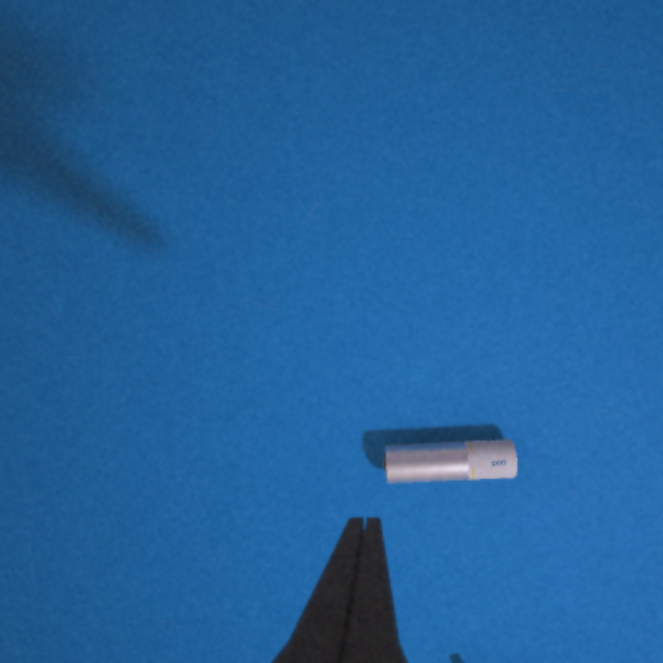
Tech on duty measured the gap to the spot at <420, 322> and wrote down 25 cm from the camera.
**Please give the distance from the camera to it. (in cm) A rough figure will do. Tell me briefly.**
The depth of the spot at <420, 322> is 25 cm.

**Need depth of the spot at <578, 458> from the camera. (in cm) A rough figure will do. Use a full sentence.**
The z-distance from the camera to the spot at <578, 458> is 25 cm.

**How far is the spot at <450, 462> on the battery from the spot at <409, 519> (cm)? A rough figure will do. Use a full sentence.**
A string stretched from the spot at <450, 462> on the battery to the spot at <409, 519> would measure 5 cm.

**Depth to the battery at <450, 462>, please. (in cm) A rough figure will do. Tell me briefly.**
The battery at <450, 462> is at a depth of 24 cm.

